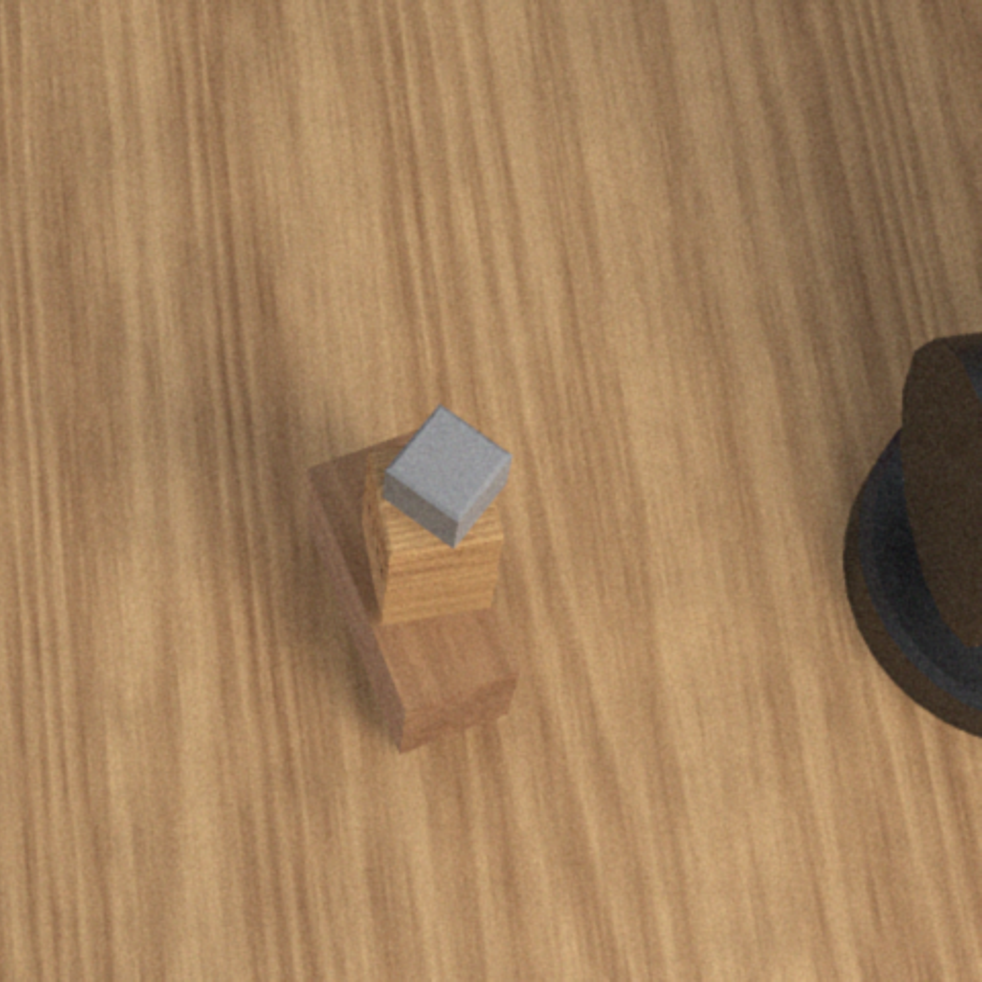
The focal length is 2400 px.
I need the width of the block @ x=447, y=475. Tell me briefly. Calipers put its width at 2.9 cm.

It's 2.9 cm.

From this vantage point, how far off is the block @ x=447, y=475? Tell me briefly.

66.6 cm from the camera.

